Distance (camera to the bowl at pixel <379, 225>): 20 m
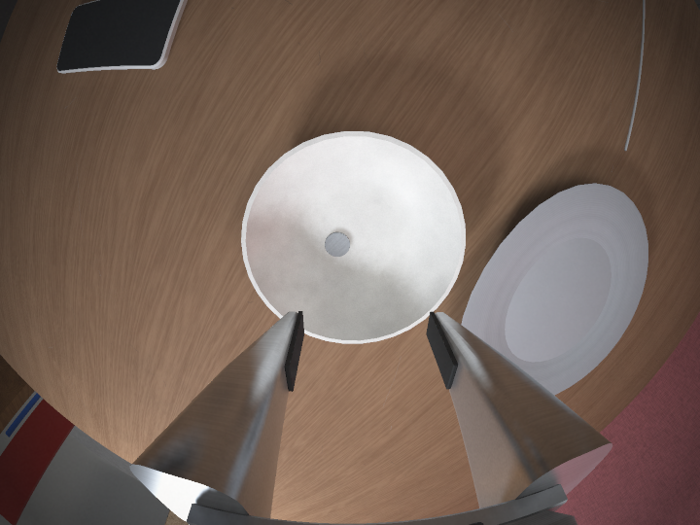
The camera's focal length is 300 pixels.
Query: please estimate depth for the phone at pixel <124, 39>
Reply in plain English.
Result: It's roughly 13 cm from the lens.
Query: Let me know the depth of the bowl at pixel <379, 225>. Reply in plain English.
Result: It looks closer to 20 cm, so I'd double-check that 20 m.
